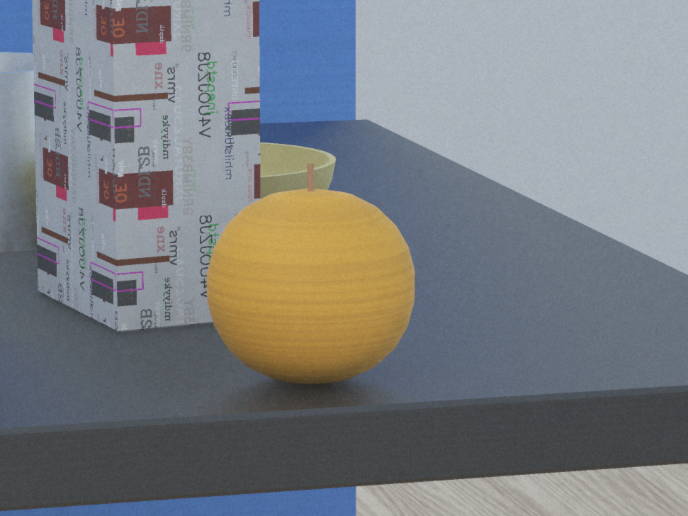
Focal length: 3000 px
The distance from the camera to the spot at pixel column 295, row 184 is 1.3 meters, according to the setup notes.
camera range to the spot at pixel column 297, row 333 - 1.052 meters
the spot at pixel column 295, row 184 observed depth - 1.3 meters
